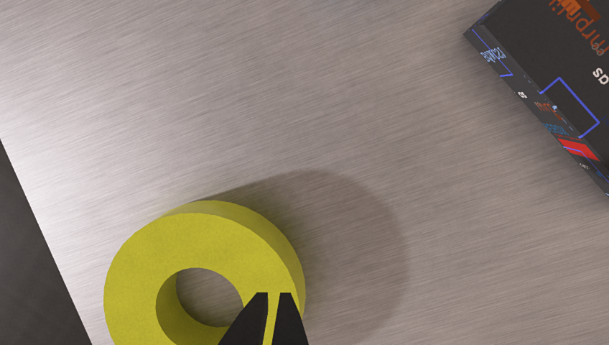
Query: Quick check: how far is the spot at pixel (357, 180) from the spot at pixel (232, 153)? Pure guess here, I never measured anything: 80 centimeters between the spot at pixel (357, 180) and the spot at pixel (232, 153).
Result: 5 centimeters
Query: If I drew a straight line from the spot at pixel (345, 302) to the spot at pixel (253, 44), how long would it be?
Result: 10 centimeters
